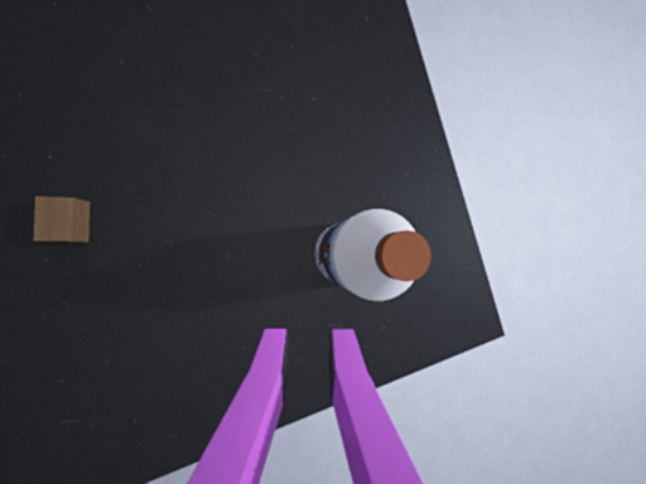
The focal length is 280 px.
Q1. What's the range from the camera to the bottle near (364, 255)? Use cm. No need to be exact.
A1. Maybe 18 cm.

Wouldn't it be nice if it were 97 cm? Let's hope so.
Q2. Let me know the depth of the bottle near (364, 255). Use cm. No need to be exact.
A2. Estimated at 18 cm.

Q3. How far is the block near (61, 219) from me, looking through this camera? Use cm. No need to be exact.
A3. The depth is 25 cm.

